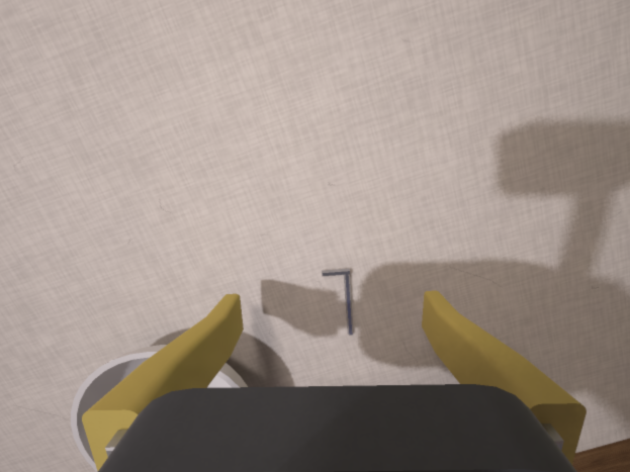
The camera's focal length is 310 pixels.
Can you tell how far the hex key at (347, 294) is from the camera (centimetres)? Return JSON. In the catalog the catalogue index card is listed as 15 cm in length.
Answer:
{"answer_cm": 17.2}
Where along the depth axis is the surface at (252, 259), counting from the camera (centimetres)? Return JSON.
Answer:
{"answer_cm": 17.1}
